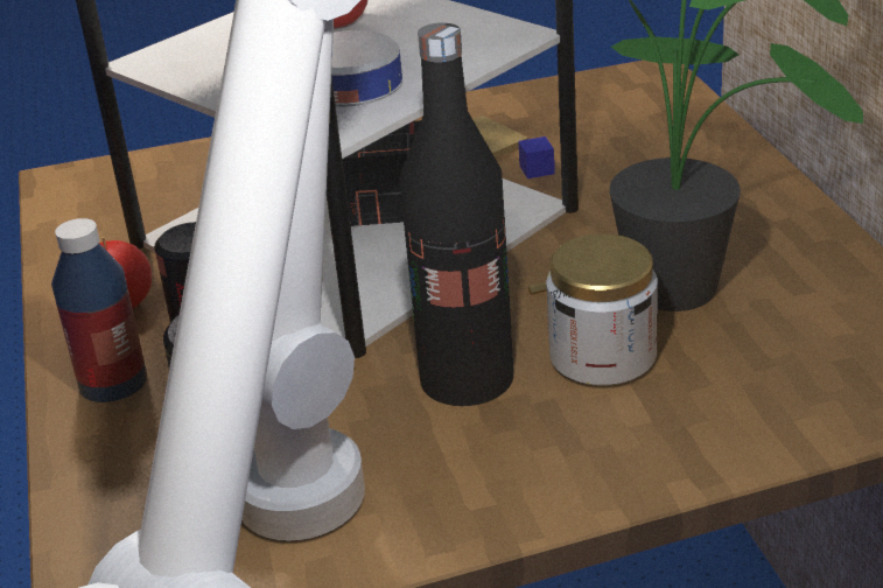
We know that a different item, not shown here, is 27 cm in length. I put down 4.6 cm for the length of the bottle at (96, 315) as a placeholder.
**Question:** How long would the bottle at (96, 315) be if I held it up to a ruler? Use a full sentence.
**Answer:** The longest visible dimension of the bottle at (96, 315) is 15.2 cm.

